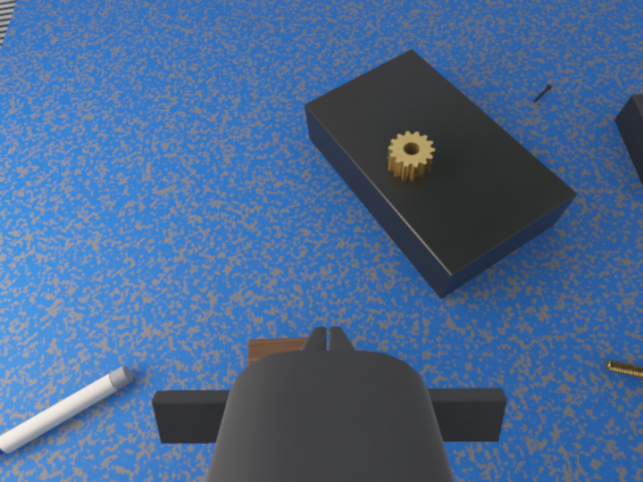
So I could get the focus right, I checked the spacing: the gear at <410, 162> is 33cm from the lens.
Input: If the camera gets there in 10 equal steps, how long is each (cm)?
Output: 3.3cm
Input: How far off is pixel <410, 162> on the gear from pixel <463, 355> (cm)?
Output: 14.7cm
